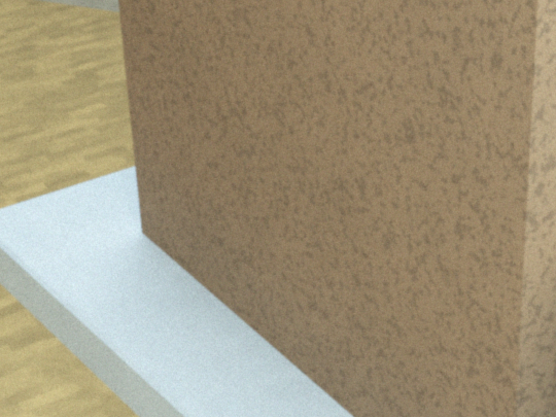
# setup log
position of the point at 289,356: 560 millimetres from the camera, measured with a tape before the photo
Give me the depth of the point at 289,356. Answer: 560 millimetres.
